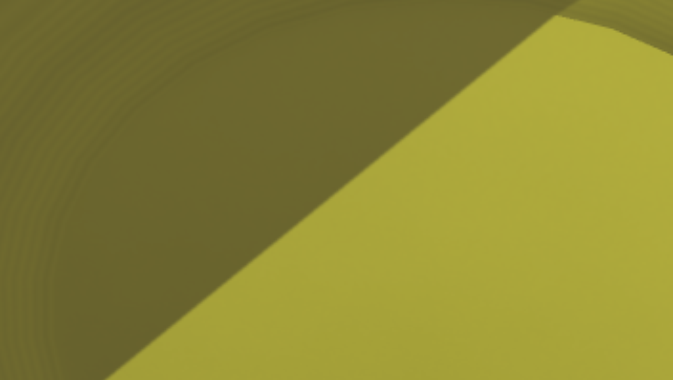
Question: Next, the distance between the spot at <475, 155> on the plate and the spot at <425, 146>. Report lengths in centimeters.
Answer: 0.5 centimeters

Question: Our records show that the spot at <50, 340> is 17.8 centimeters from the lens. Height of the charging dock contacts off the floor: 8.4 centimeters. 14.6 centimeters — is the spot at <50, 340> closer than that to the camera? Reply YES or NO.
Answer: NO

